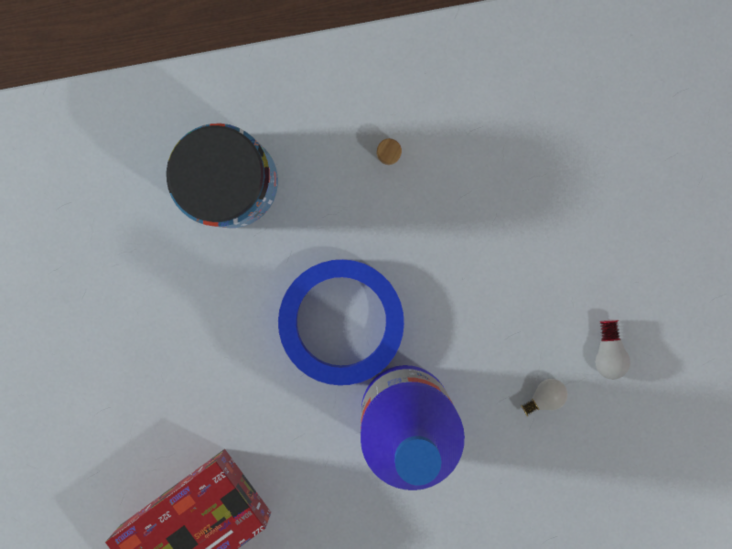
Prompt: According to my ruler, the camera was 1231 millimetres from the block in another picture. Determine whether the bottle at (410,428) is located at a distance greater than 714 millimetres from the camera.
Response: yes

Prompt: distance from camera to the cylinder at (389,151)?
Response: About 1201 millimetres.

